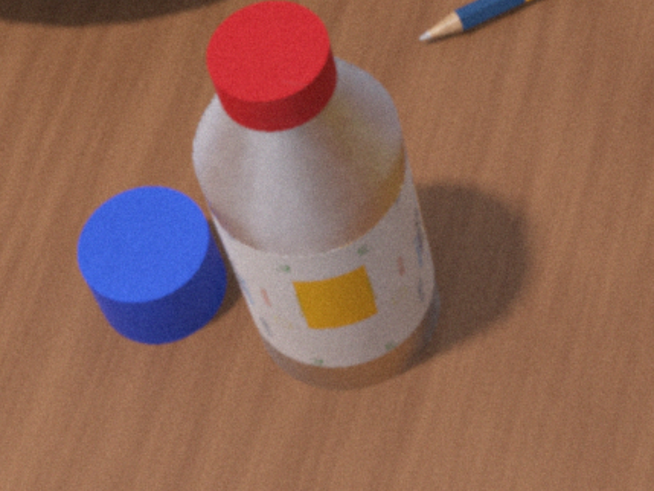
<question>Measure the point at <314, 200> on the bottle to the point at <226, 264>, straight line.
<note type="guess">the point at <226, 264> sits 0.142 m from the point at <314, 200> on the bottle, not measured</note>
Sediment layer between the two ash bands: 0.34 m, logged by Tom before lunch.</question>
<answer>Approx. 0.113 m.</answer>
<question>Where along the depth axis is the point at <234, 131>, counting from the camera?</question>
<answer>Approx. 0.477 m.</answer>
